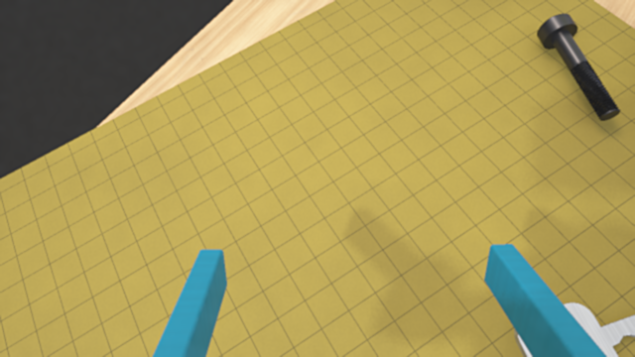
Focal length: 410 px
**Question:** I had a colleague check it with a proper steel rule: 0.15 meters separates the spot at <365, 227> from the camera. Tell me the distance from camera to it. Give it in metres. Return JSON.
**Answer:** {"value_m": 0.15}

